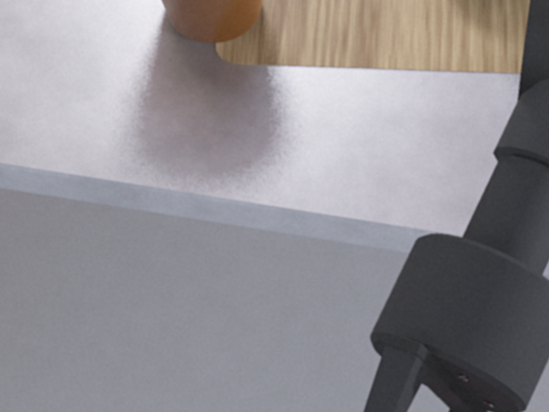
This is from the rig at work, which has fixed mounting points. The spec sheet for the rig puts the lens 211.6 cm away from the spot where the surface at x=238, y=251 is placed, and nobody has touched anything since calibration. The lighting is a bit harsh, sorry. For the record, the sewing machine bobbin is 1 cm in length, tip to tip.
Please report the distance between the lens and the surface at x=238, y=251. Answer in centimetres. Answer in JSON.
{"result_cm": 211.6}
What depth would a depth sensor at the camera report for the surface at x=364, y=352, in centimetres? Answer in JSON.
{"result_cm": 205.1}
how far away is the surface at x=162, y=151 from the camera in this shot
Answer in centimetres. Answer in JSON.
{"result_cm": 131.8}
